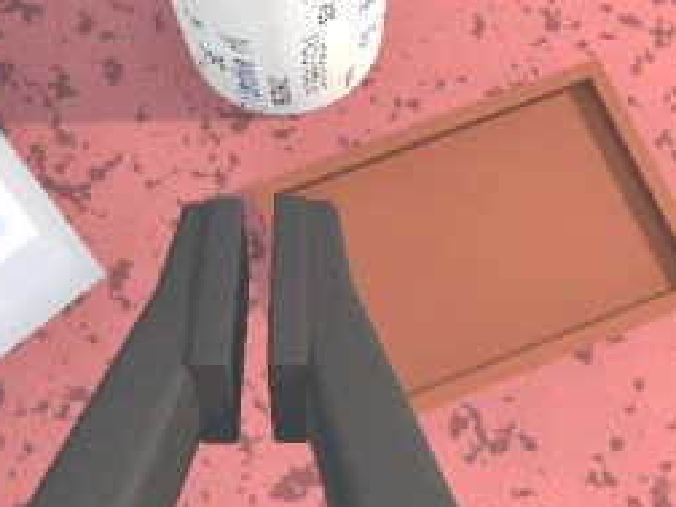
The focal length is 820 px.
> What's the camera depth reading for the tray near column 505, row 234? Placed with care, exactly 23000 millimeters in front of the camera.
23000 millimeters can't be right. It looks like about 288 millimeters.
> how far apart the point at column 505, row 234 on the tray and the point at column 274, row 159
86 millimeters.
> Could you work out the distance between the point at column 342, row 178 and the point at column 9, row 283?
117 millimeters.
